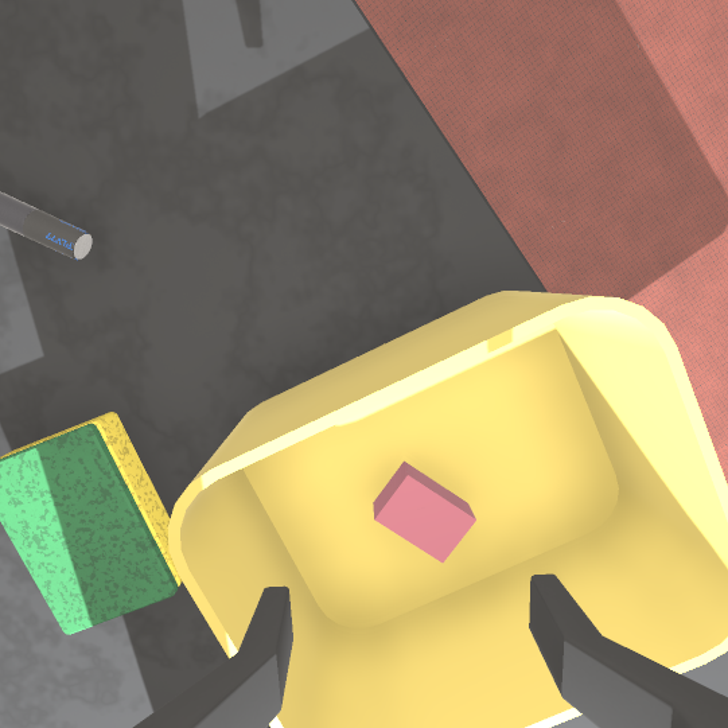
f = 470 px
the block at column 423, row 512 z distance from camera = 23 centimeters
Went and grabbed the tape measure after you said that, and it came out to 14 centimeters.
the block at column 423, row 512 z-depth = 14 centimeters
